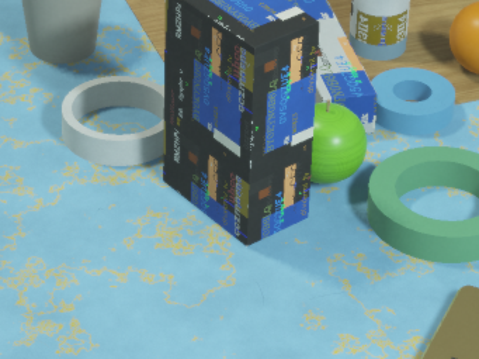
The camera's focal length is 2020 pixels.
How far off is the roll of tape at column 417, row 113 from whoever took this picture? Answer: 1.61 meters from the camera.
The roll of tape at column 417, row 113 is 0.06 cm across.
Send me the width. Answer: 0.06 cm can't be right. It looks like about 0.06 meters.
